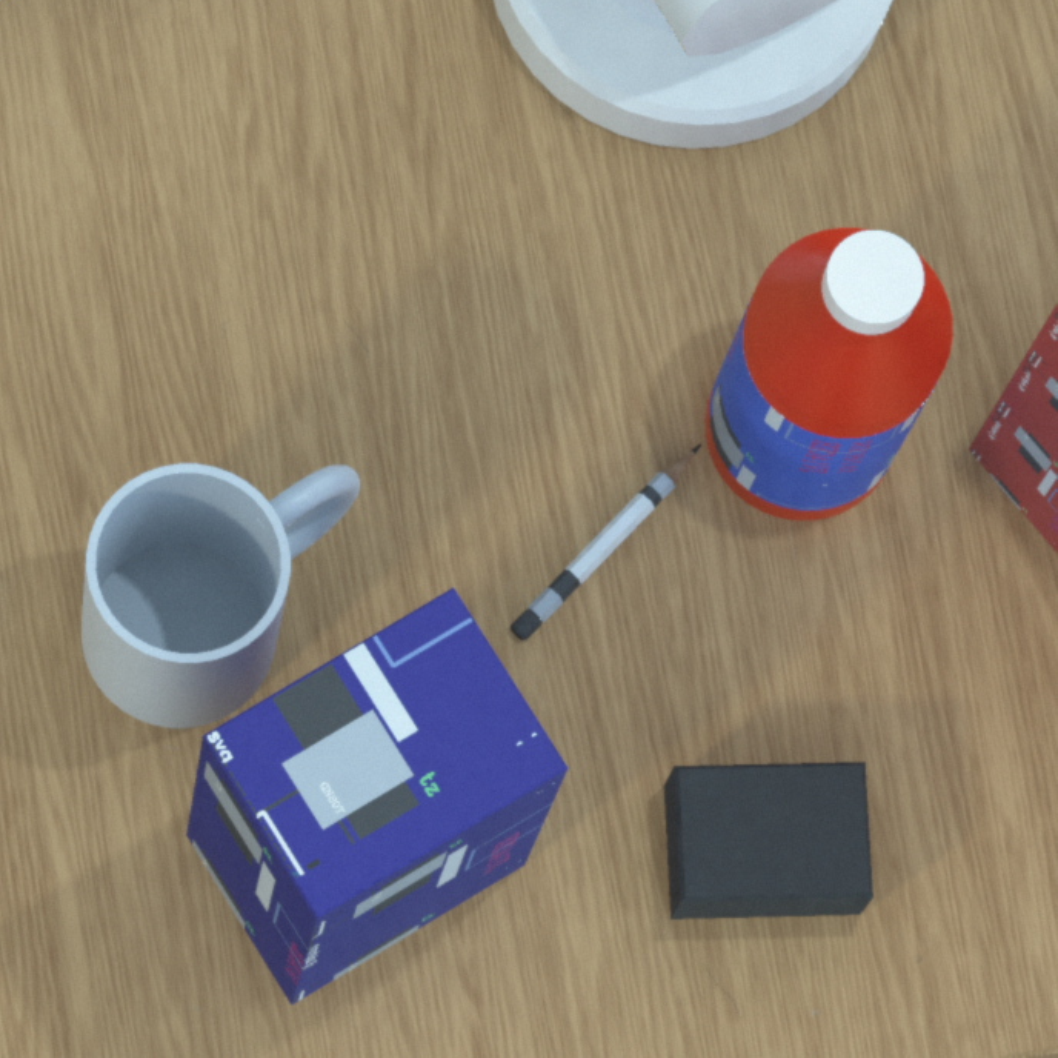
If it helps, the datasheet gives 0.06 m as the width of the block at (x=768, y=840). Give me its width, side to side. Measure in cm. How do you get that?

Physical size = 6.0 cm (as stated)
Answer: 6.0 cm
